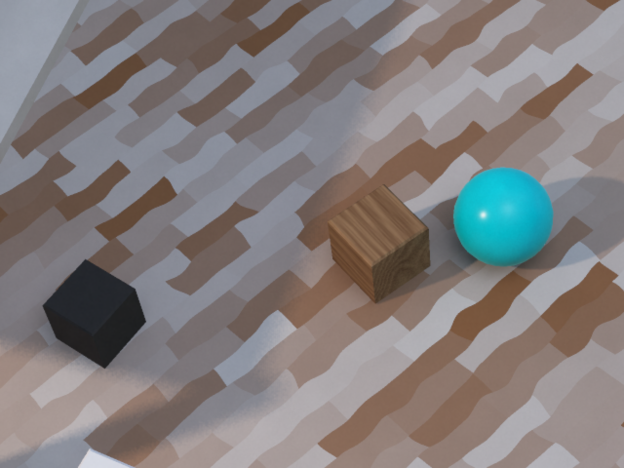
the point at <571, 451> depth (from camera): 68.1 cm
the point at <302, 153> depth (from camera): 78.9 cm
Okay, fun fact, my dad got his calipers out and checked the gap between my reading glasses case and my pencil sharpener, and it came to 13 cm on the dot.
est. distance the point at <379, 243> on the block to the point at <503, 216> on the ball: 5.7 cm
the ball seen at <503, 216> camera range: 70.5 cm
